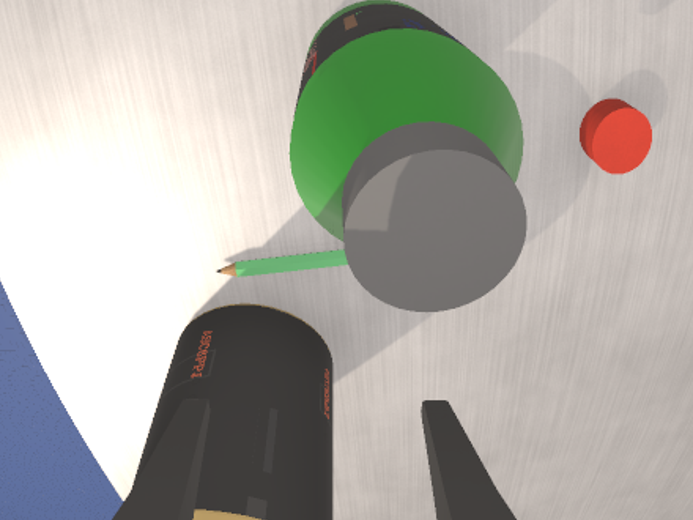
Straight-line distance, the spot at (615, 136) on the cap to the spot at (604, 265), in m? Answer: 0.069m
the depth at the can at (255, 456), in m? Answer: 0.165m
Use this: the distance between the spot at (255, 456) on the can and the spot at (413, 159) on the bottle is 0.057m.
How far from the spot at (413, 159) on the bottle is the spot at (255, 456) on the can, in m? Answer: 0.057m
